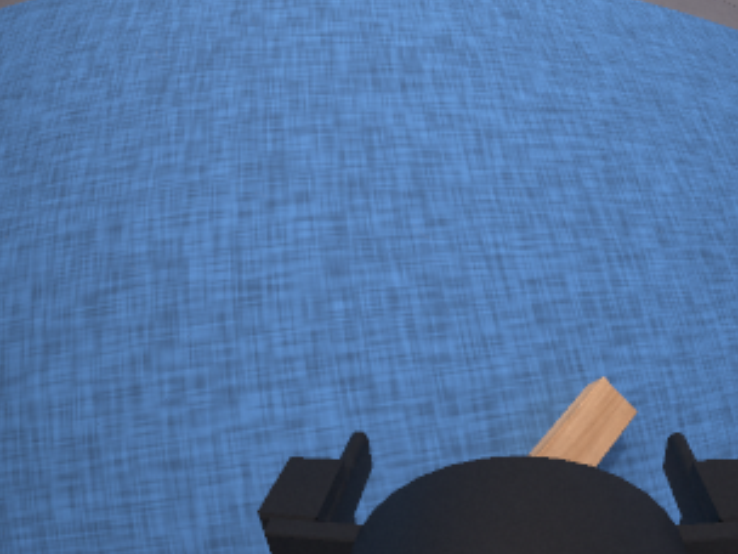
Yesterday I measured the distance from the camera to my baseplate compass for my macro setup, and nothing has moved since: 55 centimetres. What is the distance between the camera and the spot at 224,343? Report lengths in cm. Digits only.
27
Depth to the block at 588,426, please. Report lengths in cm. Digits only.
24.6
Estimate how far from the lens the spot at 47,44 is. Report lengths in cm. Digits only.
35.1
